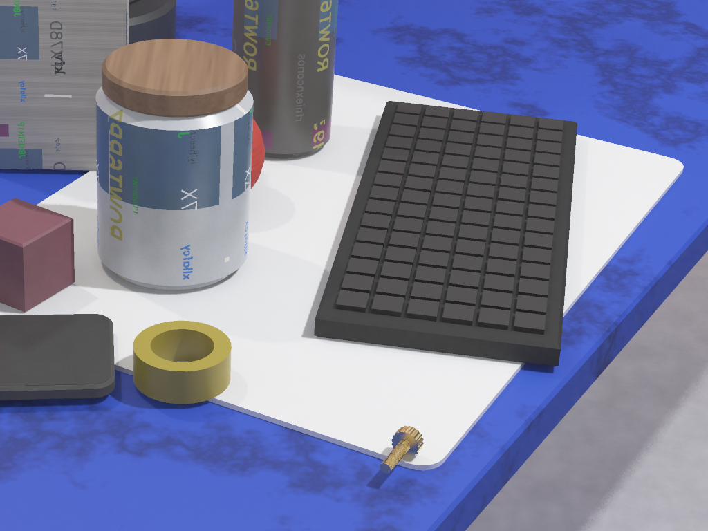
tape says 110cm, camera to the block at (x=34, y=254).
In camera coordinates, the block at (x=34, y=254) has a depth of 110cm.
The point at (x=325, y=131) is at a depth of 134.7cm.
